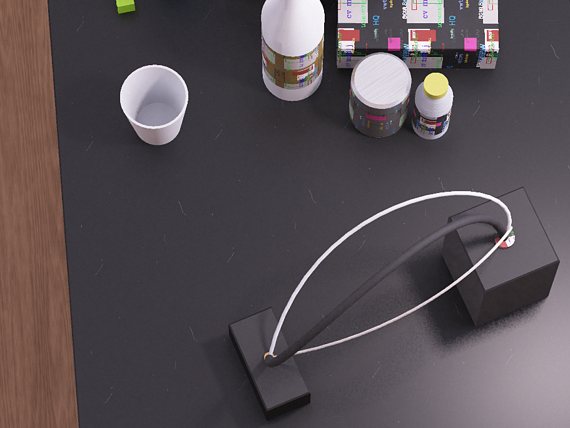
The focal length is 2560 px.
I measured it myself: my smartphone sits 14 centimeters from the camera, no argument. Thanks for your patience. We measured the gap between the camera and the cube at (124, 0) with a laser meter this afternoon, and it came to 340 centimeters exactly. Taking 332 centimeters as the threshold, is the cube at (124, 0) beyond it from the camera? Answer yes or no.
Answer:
yes
